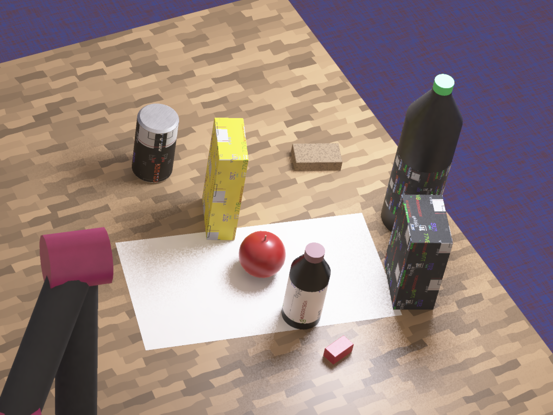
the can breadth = 0.06 meters
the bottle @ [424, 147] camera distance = 2.94 meters
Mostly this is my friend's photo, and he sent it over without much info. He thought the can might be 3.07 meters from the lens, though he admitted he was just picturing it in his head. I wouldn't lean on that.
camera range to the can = 3.02 meters
